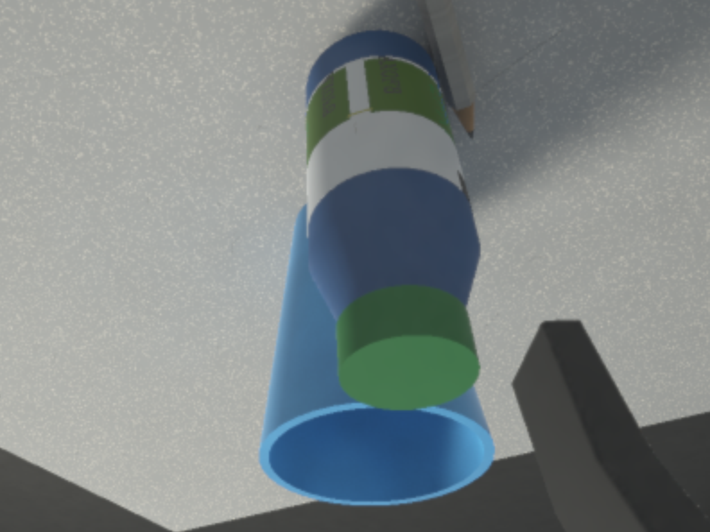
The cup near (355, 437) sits 0.235 meters from the camera.
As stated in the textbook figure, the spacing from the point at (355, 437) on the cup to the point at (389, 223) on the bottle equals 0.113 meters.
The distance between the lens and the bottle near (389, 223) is 0.147 meters.
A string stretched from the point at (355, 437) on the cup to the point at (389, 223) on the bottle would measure 0.113 meters.
